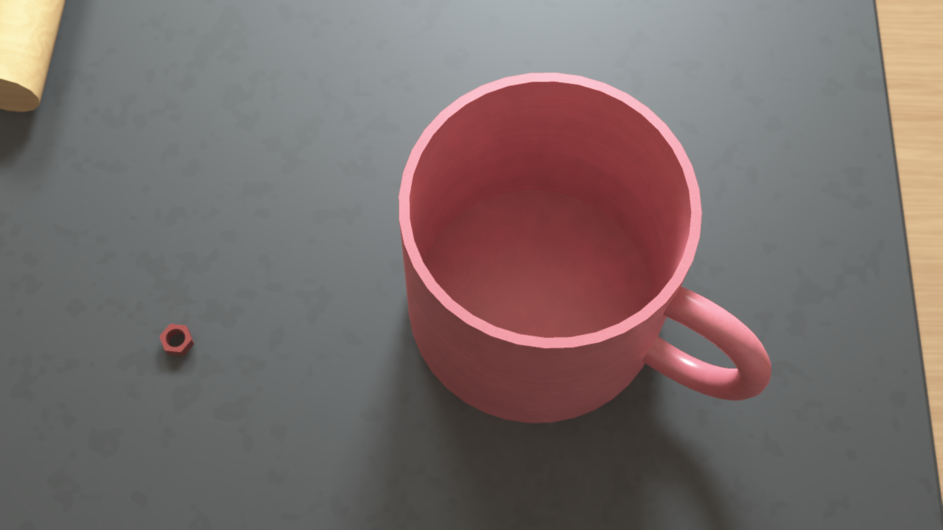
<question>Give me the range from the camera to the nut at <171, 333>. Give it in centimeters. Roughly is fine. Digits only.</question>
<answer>43</answer>
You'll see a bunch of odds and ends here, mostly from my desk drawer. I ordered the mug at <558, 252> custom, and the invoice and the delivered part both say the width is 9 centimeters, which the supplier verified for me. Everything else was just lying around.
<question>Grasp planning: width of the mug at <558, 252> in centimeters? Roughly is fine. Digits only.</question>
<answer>9</answer>
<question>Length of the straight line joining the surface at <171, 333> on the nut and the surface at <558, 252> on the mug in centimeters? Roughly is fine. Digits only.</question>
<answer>14</answer>
